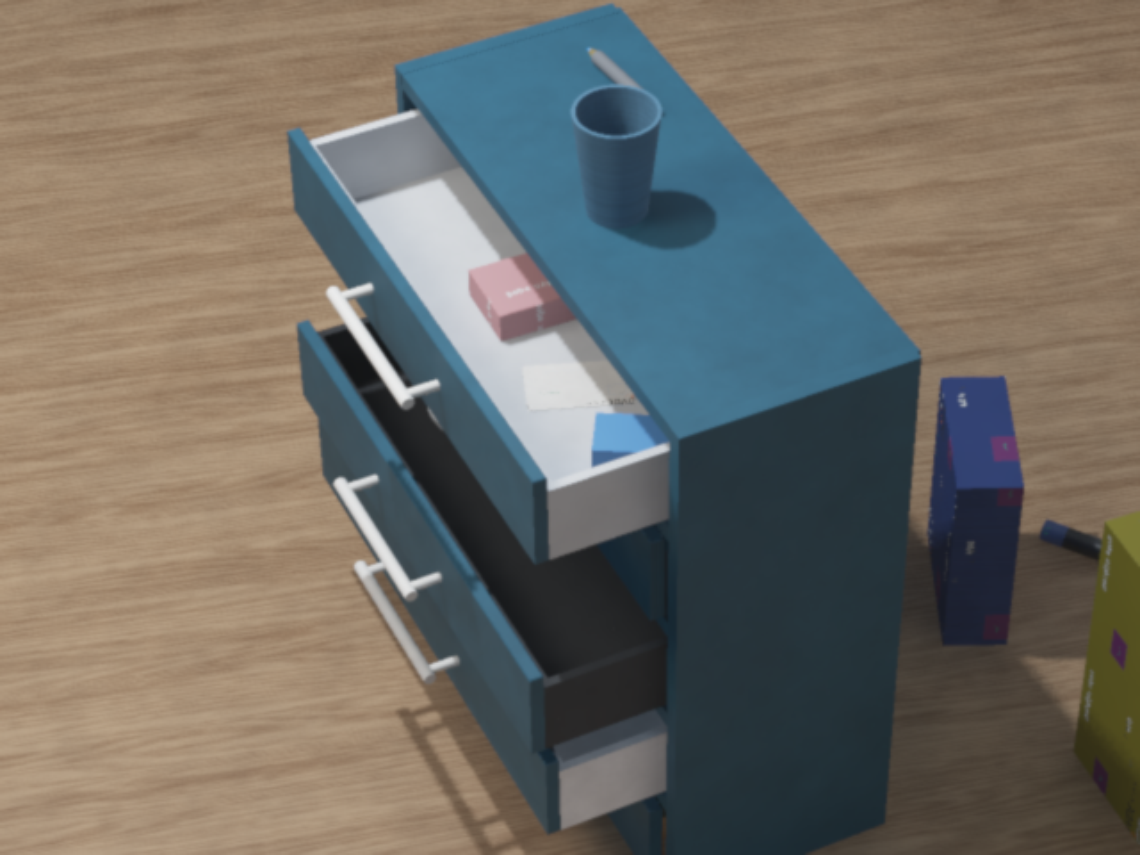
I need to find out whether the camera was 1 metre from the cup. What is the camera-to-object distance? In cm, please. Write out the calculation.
Actual size ≈ 6.0 cm
Opposite edges: (578, 156), (654, 156)
Size in the image = 654 − 578 = 76 px
Focal length ≈ 3160 px
Distance = focal length × actual size ÷ size in the image = 3160 × 6.0 ÷ 76 = 249.5 cm
